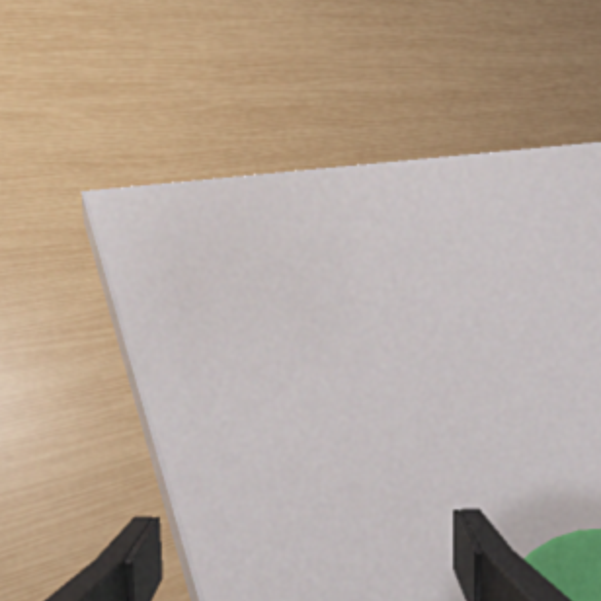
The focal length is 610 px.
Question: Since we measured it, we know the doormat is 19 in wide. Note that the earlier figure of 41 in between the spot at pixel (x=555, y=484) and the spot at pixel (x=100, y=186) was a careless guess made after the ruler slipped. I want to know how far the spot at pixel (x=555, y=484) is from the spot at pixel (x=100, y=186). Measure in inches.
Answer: 46.8 in

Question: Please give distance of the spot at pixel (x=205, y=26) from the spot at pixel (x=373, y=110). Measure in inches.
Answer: 20.3 in

